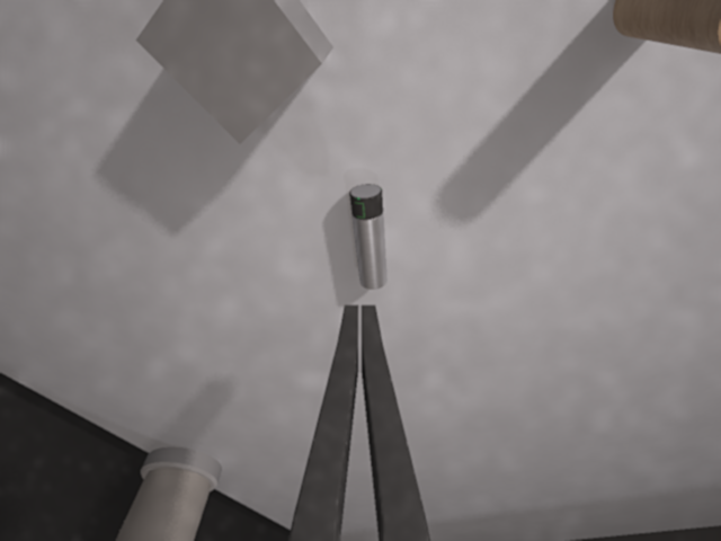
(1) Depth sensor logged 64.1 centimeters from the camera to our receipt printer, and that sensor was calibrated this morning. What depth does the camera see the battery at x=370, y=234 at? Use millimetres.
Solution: It's roughly 201 mm from the lens.
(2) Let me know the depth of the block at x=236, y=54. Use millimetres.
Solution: Somewhere near 123 mm.
